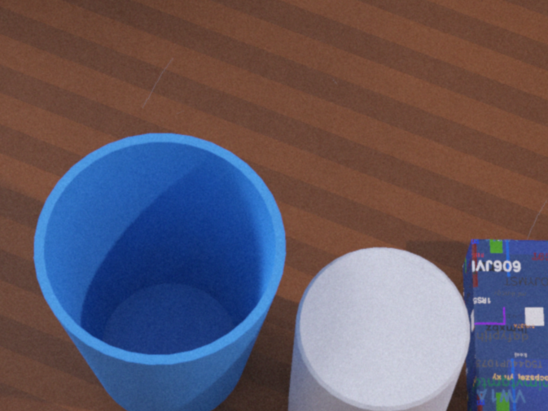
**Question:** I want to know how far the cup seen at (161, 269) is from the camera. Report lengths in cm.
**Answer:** Its depth is about 62.4 cm.

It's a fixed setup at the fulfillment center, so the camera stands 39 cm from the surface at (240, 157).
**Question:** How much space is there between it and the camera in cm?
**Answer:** The depth is 39 cm.

